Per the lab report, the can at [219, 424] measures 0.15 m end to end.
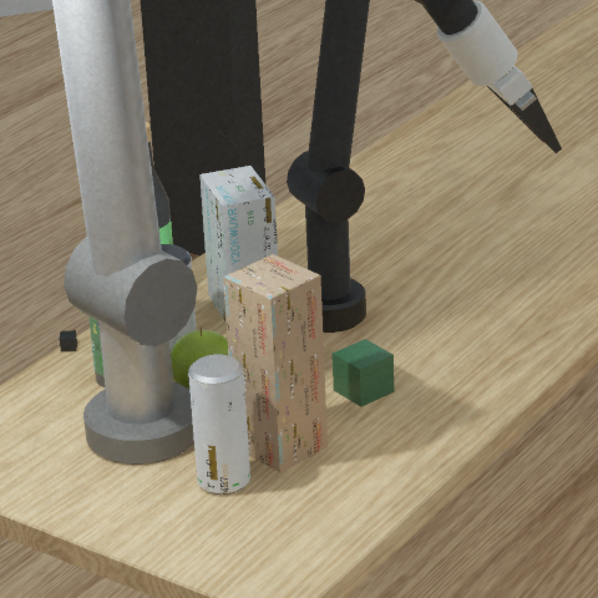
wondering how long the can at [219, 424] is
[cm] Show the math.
Actual span ~ 15.0 cm (from the question)
Answer: 15.0 cm
